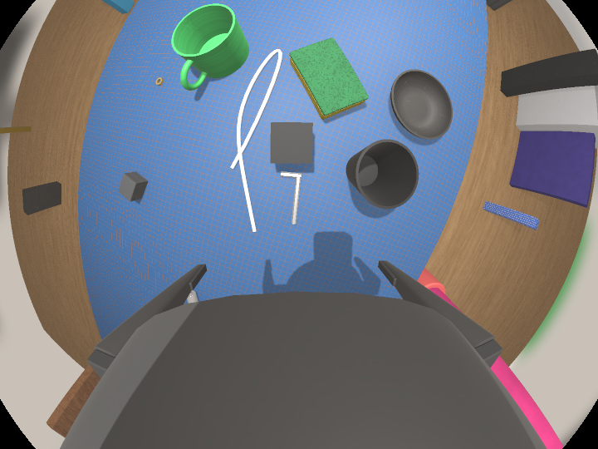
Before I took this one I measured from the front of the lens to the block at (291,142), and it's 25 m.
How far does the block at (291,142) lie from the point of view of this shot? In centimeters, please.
I think there's been a mix-up: it looks like 24.9 cm, not 25 m.
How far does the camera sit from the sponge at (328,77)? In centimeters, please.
approximately 24 cm
